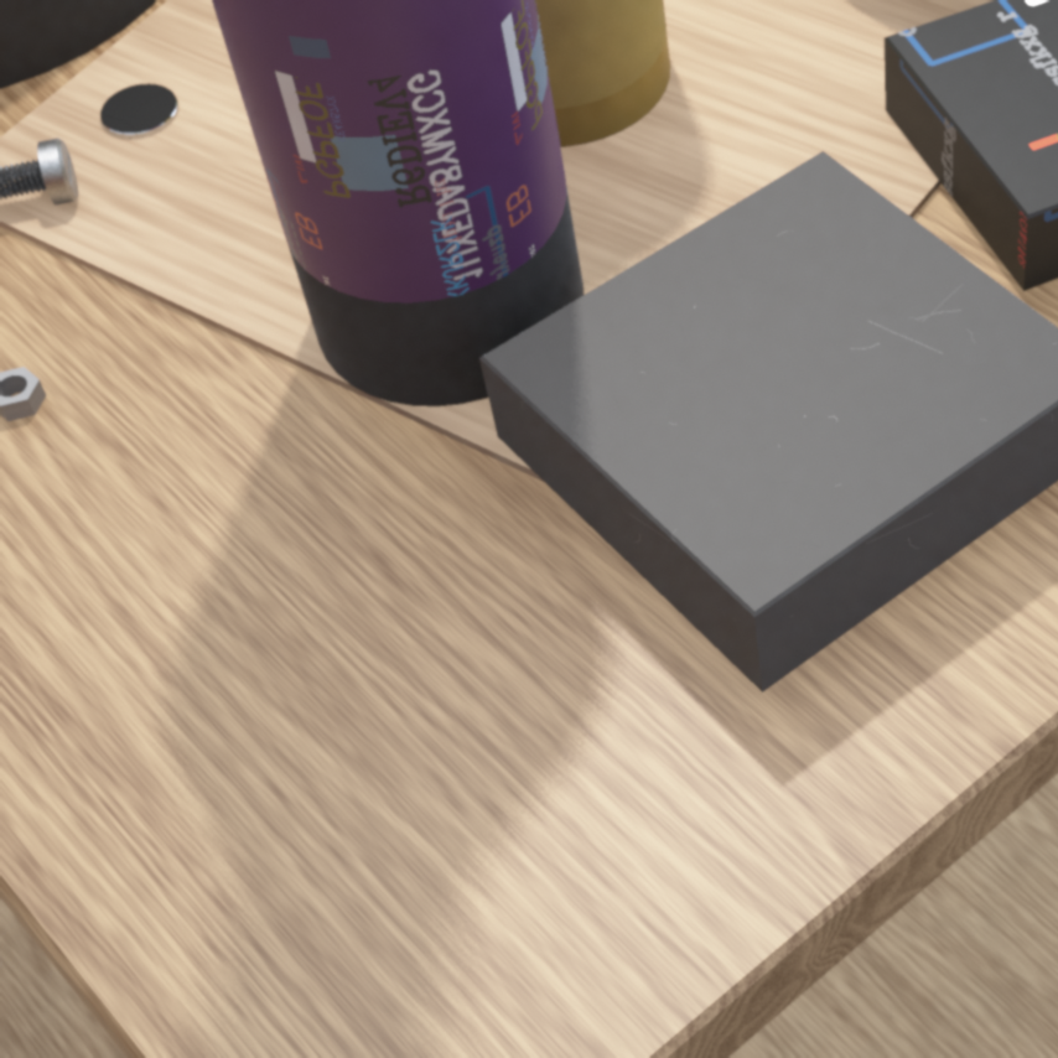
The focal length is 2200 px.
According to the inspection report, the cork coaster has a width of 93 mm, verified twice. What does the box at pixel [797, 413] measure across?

Around 121 mm across.

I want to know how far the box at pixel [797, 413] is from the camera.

Roughly 547 mm from the viewpoint.

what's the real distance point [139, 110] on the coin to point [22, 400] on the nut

Around 122 mm.

